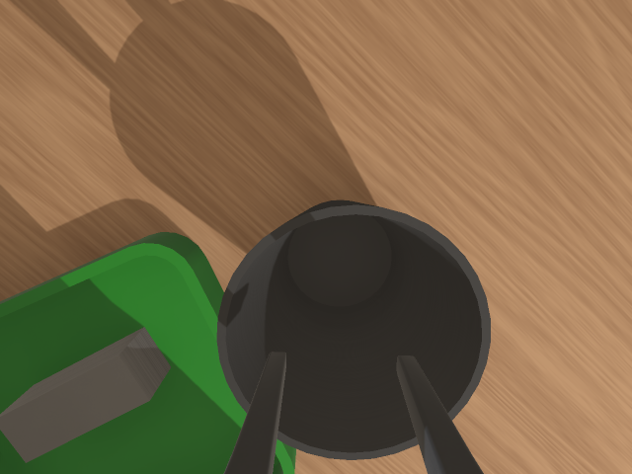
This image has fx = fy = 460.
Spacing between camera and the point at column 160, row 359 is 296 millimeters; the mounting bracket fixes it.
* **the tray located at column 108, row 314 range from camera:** 296 millimeters.
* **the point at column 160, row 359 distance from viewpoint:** 296 millimeters.
